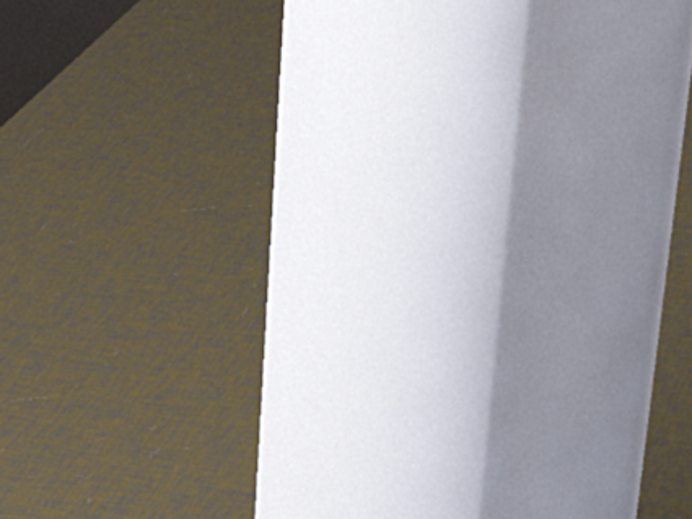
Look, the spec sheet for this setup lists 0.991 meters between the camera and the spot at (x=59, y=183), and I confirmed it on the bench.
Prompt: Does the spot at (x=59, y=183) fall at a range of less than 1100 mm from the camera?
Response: Yes

